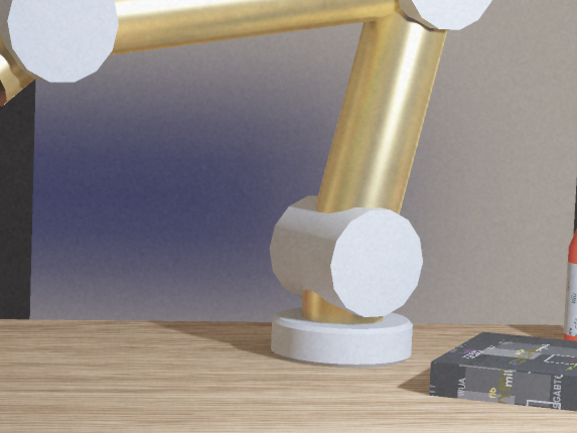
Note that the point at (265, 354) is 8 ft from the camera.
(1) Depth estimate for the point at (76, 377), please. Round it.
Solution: 7 ft
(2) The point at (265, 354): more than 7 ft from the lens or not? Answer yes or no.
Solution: yes
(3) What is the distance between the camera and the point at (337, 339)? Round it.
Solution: 8 ft
